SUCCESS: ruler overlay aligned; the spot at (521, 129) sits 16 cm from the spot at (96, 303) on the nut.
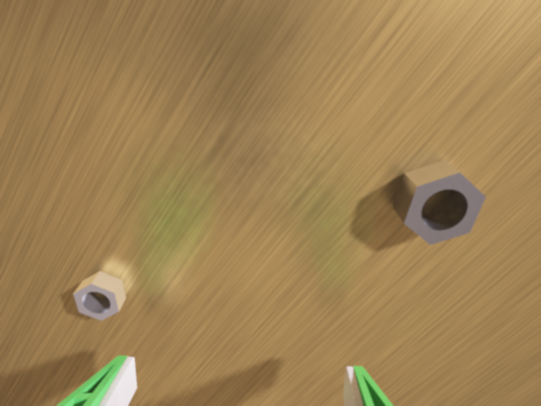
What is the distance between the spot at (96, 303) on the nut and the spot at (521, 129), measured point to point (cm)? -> 16 centimetres.
